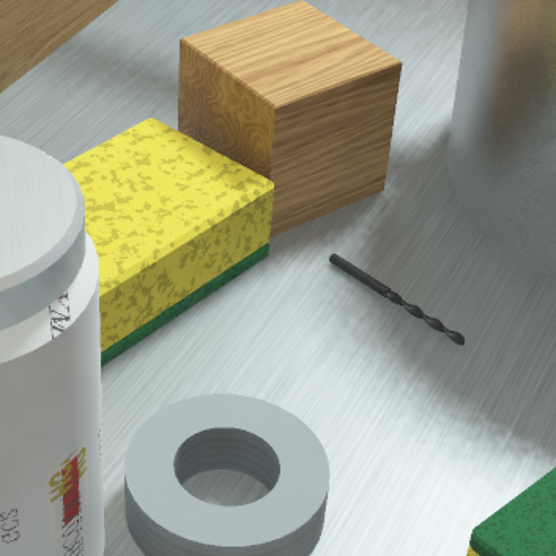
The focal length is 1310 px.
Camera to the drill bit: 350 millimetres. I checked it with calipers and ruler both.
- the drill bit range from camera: 350 millimetres
